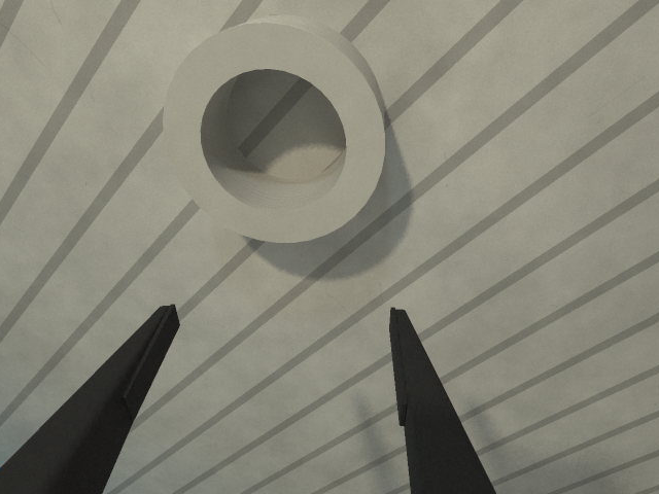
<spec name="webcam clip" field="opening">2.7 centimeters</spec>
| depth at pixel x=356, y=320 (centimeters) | 34.8 |
